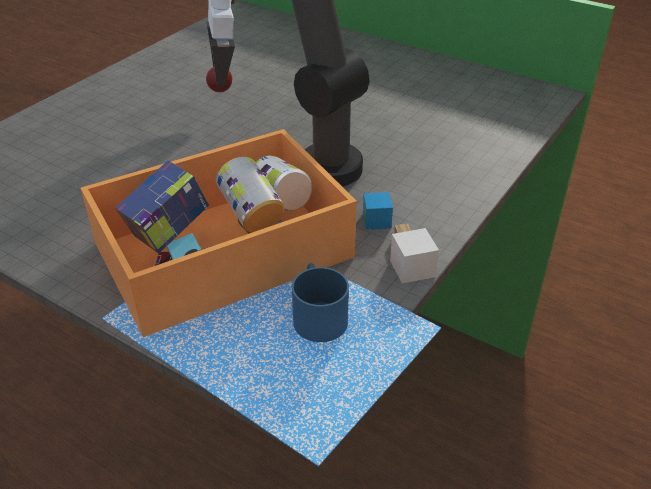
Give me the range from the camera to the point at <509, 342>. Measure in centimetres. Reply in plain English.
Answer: Its depth is about 229.7 centimeters.
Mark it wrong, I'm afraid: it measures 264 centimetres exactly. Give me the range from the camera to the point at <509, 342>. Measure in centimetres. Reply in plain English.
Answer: 264 centimeters.
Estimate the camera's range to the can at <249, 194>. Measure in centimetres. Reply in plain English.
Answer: Depth: 130.1 centimeters.
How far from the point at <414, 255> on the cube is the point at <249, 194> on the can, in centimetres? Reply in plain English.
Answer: 32.4 centimeters
